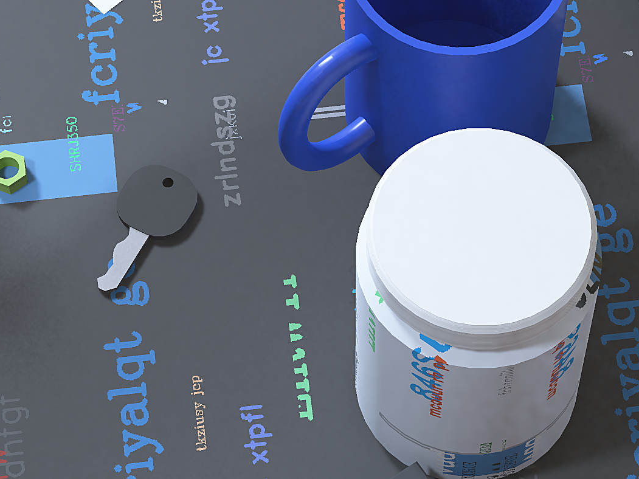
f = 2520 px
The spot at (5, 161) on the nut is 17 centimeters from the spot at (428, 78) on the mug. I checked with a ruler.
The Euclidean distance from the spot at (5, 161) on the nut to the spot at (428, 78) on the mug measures 17 centimeters.
